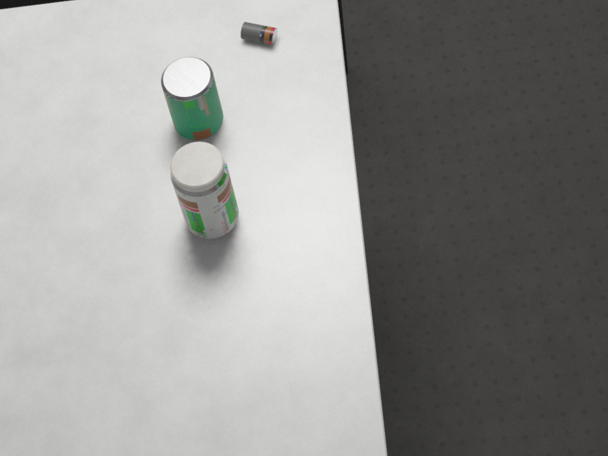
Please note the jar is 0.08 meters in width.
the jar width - 0.08 meters
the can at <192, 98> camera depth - 1.96 meters
